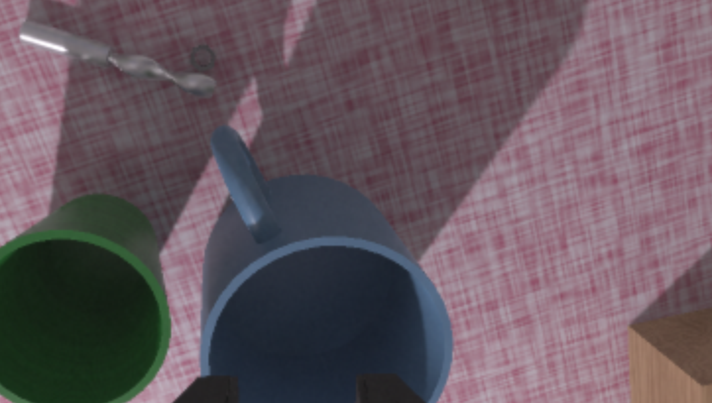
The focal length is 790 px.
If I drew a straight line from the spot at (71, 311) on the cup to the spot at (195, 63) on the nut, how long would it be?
Approximately 113 mm

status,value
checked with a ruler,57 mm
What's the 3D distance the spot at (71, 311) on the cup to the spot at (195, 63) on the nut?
57 mm

